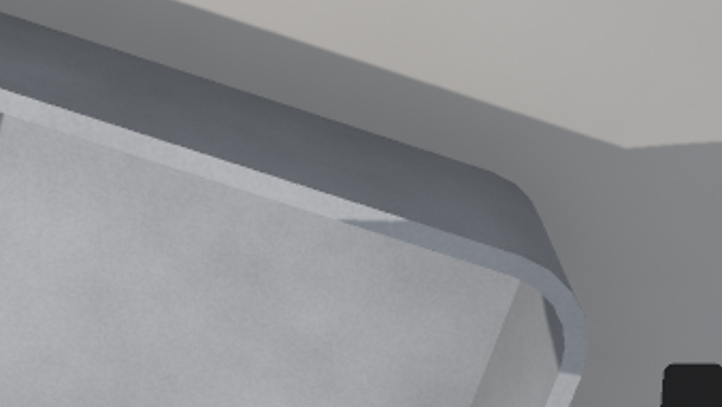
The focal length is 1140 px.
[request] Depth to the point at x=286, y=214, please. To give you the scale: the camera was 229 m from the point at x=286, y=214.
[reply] It looks closer to 229mm, so I'd double-check that 229 m.
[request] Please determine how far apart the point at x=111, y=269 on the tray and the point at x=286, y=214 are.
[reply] 38mm
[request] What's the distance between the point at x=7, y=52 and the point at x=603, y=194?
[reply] 118mm
